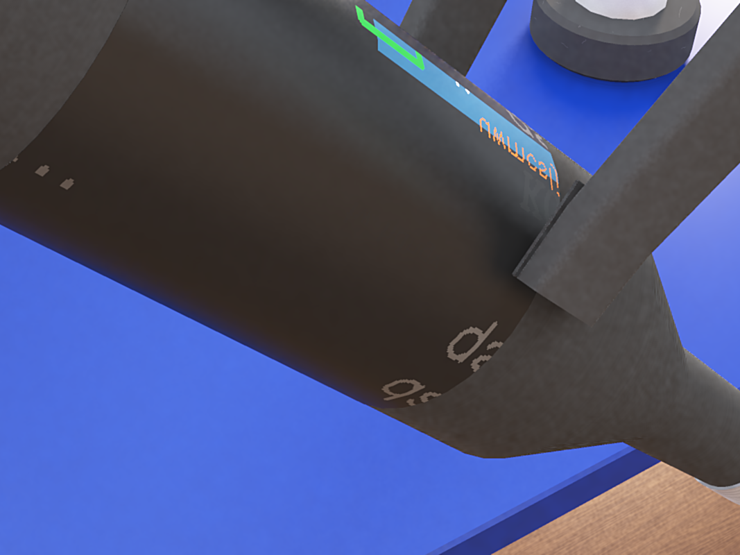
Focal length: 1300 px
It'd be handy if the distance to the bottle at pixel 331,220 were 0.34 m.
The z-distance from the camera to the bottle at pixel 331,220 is 0.244 m.
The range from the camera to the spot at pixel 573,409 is 0.297 m.
